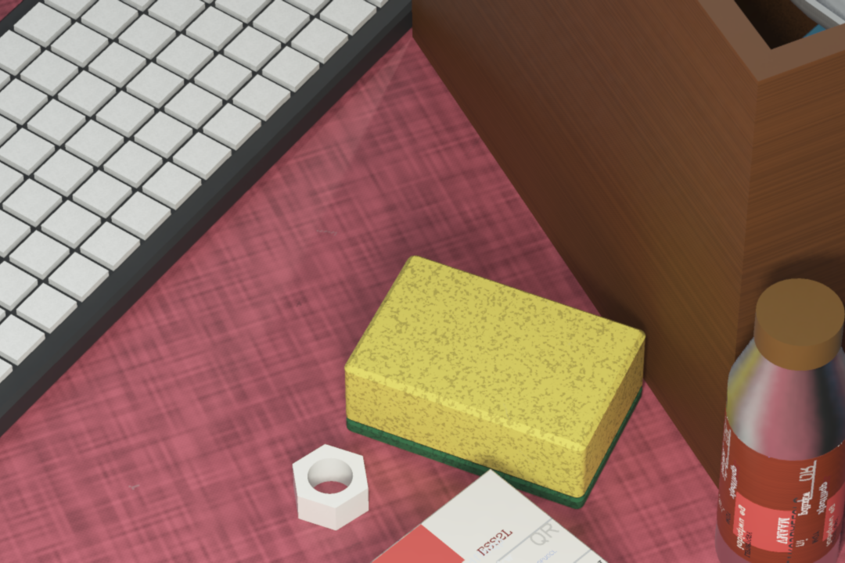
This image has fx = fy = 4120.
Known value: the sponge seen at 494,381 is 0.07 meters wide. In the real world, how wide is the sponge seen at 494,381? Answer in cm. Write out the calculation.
Real size ≈ 7.0 cm, as given
Answer: 7.0 cm
